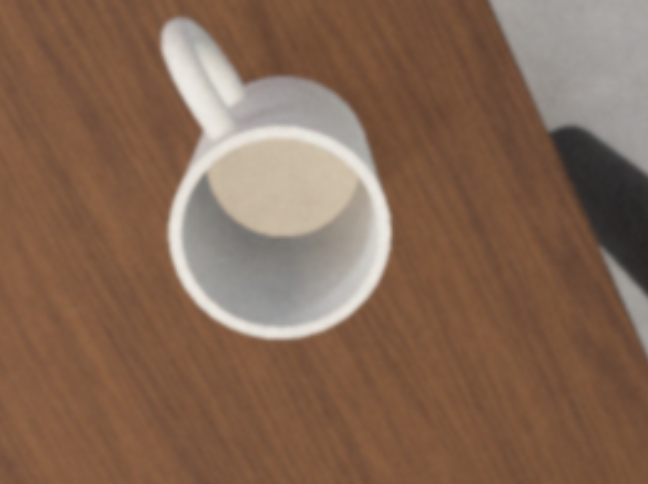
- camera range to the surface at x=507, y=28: 132 centimetres
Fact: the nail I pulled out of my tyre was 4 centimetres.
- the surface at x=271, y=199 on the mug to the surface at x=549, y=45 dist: 98 centimetres
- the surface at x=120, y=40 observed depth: 41 centimetres
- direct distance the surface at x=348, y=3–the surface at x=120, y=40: 9 centimetres
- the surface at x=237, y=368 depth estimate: 45 centimetres
